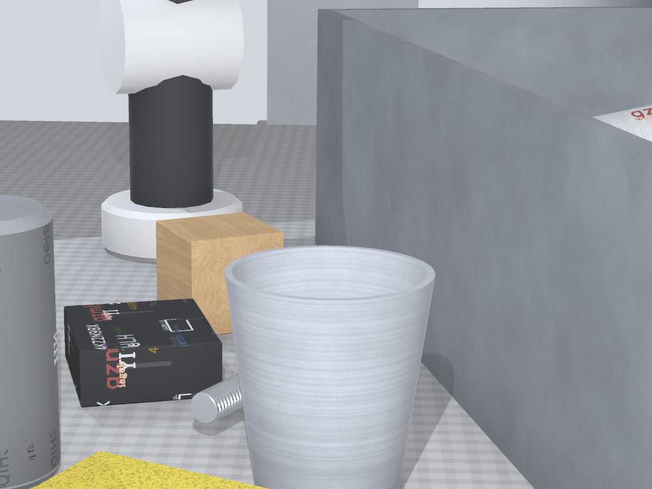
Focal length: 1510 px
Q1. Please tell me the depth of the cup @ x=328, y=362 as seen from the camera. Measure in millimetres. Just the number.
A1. 604

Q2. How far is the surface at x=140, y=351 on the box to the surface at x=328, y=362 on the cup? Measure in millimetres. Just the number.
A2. 185

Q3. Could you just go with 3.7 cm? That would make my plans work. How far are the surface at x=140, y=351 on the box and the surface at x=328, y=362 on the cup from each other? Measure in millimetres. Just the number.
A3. 185

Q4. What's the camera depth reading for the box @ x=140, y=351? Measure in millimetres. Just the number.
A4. 762

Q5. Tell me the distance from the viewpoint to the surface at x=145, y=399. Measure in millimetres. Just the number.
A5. 769

